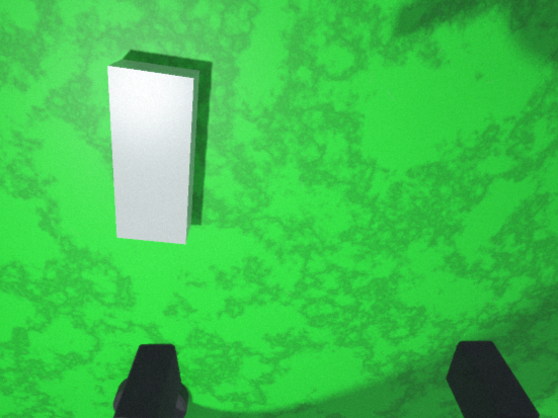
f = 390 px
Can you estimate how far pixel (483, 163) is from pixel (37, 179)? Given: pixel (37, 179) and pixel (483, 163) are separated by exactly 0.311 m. 0.311 m.
